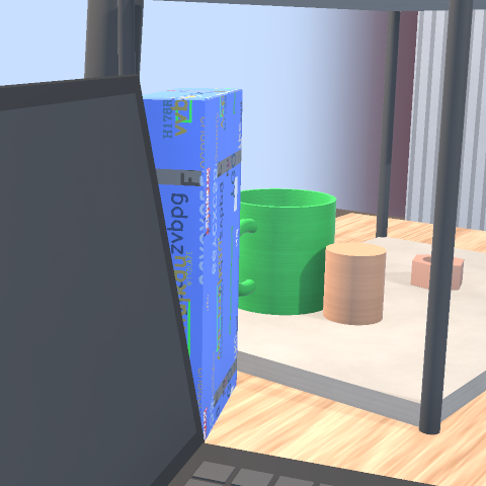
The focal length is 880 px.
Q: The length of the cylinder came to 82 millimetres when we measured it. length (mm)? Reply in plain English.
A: It's 82 millimetres long.
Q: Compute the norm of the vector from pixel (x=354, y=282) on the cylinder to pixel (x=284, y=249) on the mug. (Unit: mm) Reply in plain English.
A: I get 77 millimetres.
